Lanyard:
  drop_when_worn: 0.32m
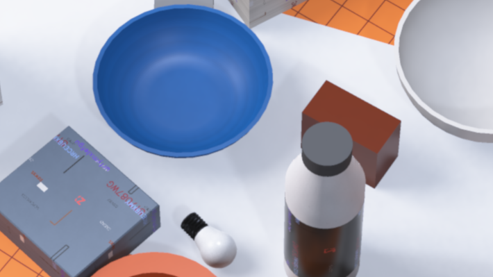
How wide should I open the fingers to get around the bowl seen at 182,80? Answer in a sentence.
I'd say 0.12m.

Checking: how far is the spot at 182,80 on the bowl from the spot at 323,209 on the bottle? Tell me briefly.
Close to 0.21m.

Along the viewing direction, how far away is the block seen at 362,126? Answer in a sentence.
It's roughly 1.61m from the lens.

